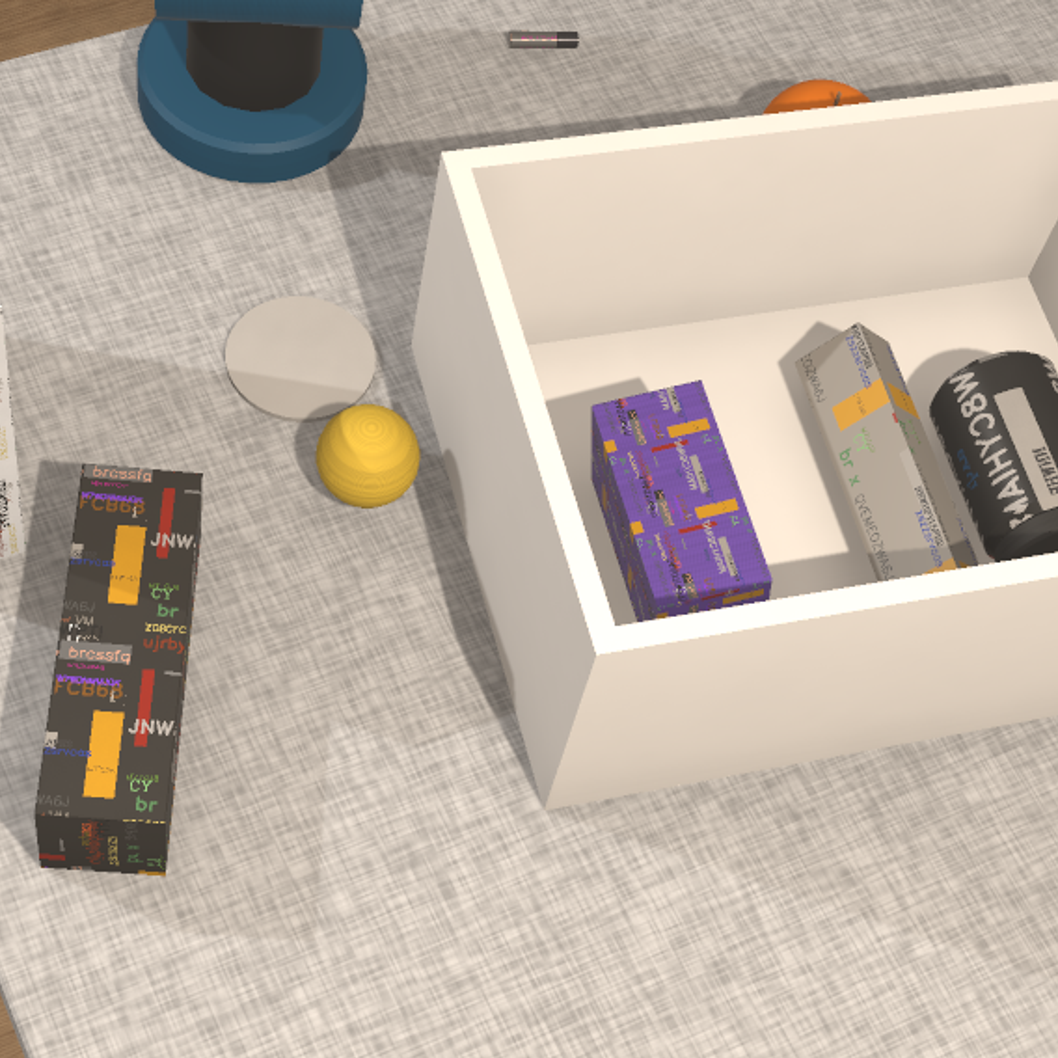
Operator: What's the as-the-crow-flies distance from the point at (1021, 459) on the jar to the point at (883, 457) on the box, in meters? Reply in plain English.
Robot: Measured in 3D, the distance from the point at (1021, 459) on the jar to the point at (883, 457) on the box is 0.07m.
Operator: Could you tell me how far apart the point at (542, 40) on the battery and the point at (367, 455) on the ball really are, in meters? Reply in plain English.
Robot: Between the point at (542, 40) on the battery and the point at (367, 455) on the ball, the distance is 0.37m.
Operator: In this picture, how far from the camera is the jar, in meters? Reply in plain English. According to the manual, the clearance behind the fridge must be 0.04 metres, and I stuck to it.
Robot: The distance between the lens and the jar is 1.26m.
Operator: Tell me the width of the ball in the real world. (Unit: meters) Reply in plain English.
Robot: Edge to edge, the ball spans 0.05m.
